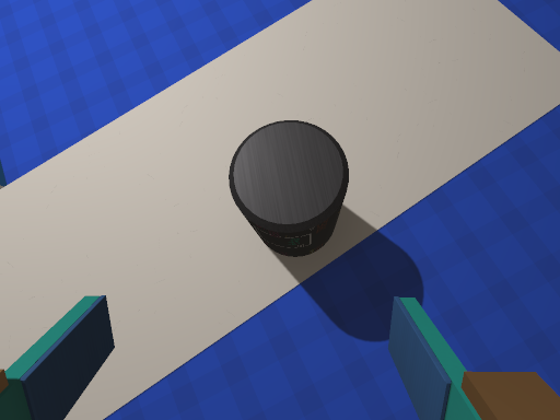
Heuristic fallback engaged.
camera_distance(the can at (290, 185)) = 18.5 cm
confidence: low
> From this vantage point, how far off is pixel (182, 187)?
Around 32.2 cm.
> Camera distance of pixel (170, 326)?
Around 28.6 cm.
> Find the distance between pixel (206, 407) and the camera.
Around 26.7 cm.
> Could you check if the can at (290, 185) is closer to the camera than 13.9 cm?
No.
